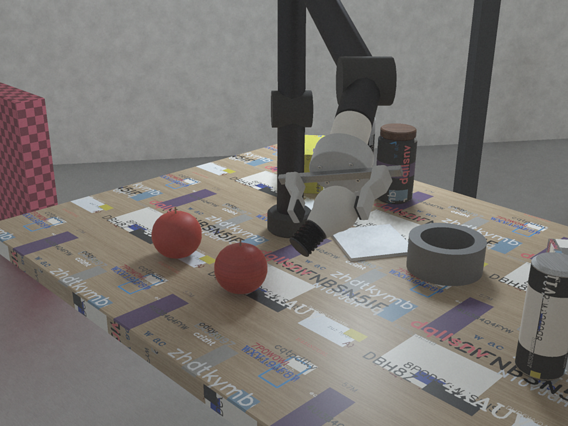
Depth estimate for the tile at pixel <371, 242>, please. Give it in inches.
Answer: 42 inches
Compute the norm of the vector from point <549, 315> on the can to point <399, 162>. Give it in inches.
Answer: 20.3 inches
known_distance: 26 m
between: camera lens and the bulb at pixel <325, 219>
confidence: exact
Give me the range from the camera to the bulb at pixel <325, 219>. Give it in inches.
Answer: I think there's been a mix-up: it looks like 25.7 inches, not 26 m.
